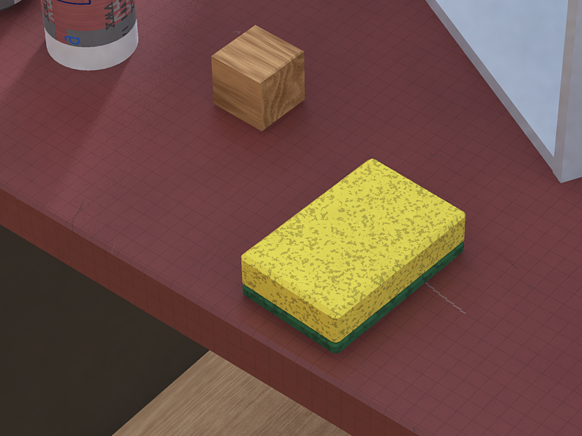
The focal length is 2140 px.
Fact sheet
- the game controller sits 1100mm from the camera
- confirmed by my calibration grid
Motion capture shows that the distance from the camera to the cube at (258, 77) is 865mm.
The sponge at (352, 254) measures 52mm across.
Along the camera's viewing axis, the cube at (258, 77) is 865mm out.
